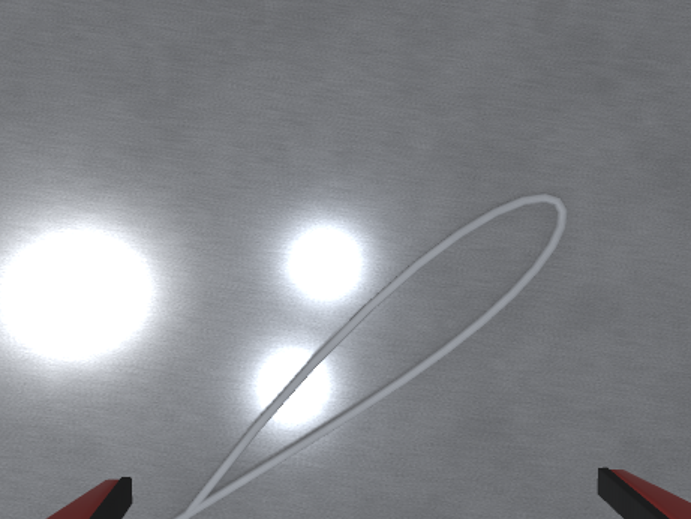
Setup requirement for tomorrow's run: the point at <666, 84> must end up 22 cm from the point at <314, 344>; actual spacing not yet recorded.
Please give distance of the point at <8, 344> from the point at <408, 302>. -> Somewhere around 25 cm.
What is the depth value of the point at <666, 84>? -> Approximately 36 cm.
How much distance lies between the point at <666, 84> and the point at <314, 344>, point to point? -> roughly 26 cm
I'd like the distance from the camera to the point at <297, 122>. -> The depth is 36 cm.
